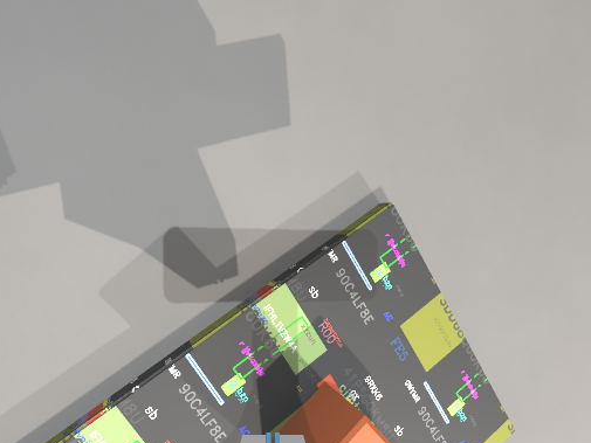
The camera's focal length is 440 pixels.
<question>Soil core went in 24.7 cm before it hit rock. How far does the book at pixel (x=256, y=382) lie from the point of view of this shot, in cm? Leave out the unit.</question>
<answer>15.5</answer>
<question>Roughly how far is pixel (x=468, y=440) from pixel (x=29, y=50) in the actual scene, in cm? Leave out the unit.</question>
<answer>22.3</answer>
